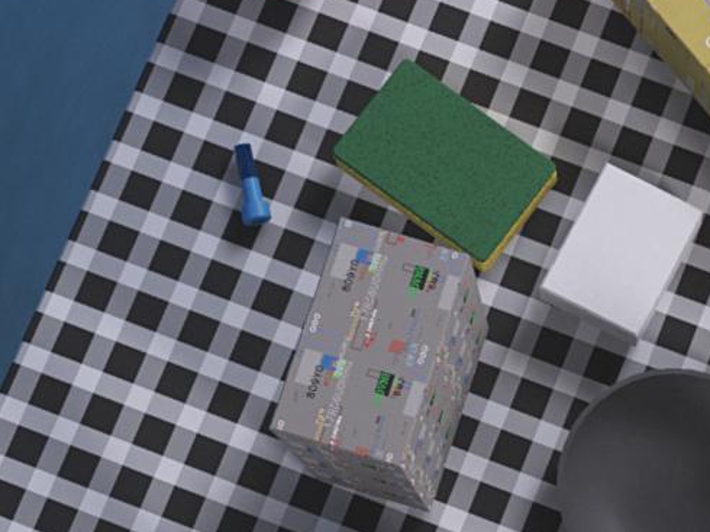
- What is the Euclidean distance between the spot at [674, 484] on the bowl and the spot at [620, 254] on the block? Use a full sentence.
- The distance from the spot at [674, 484] on the bowl to the spot at [620, 254] on the block is 0.126m.
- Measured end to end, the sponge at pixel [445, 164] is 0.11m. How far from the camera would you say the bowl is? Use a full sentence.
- The bowl sits 1.282m from the camera.
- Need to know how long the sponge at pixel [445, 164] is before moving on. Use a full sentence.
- The span of the sponge at pixel [445, 164] along its longest direction is 0.11m.
